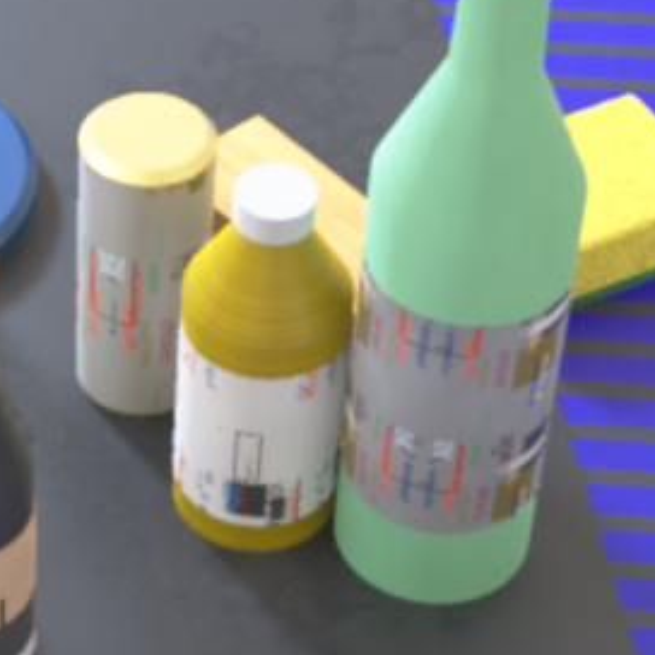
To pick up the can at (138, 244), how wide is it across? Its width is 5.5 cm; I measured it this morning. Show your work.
True size ≈ 5.5 cm (as stated)
There's nothing to calculate: the width is 5.5 cm.
